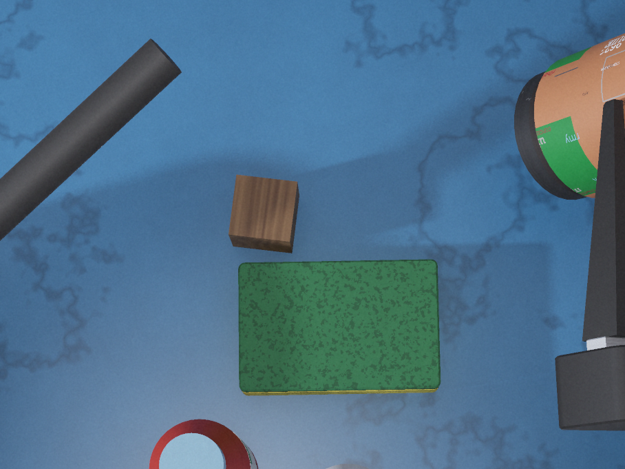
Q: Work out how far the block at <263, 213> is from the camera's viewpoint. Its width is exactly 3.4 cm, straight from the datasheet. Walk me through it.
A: Actual size: about 3.4 cm, as given
Opposite edges: (232, 210), (296, 217)
Size in pixels = sqrt((296 - 232)^2 + (217 - 210)^2) = 64 px
Focal length: about 1520 px
Distance from the camera = focal length * actual size / size in pixels = 1520 * 3.4 / 64 = 80.8 cm
